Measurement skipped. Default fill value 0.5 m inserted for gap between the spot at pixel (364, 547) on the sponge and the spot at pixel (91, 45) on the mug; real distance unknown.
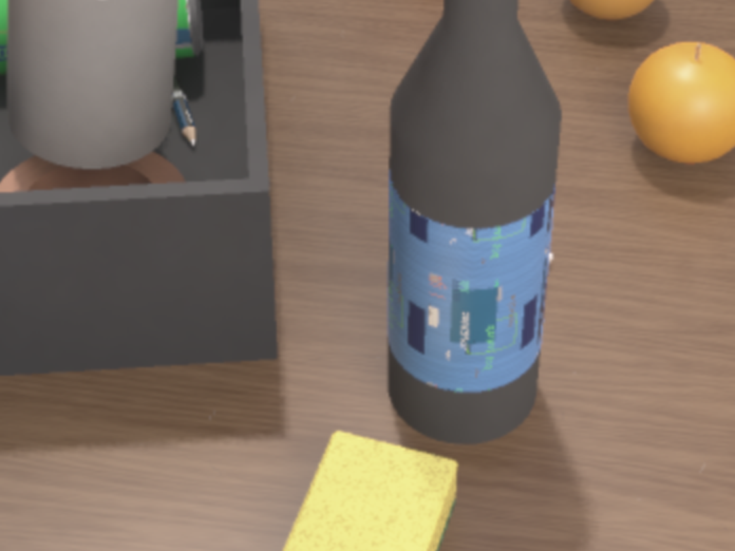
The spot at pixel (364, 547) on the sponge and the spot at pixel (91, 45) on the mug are 0.292 m apart.
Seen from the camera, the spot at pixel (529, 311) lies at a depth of 0.886 m.
